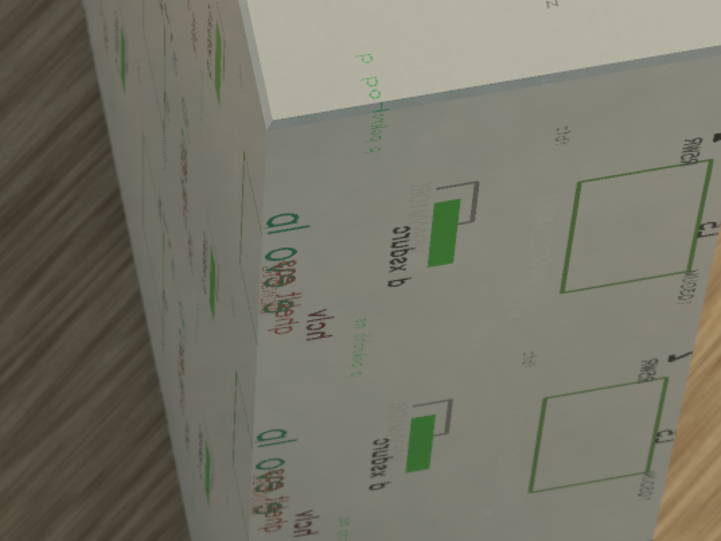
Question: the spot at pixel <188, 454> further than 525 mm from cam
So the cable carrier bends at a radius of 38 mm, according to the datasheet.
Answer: Yes

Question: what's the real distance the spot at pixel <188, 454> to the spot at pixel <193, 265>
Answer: 64 mm

